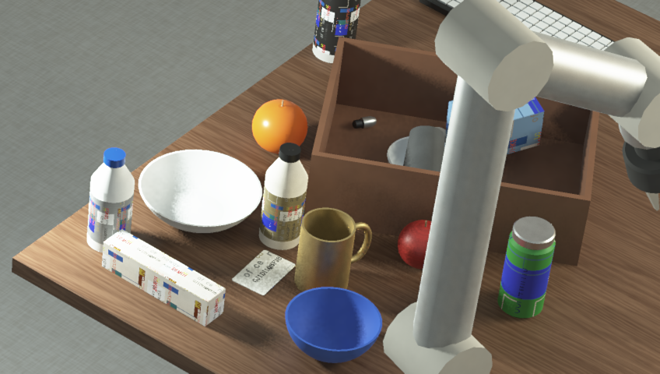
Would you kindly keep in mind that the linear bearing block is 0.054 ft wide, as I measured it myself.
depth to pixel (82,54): 18.5 ft
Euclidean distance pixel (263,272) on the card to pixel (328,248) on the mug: 0.4 ft
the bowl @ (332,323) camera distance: 12.9 ft
